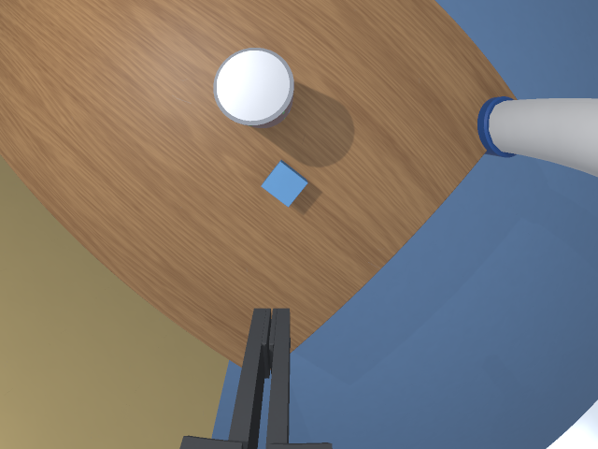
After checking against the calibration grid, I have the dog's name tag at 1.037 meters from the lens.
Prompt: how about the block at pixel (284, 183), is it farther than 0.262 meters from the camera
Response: Yep.

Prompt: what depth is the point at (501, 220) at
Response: It's 1.222 meters away.

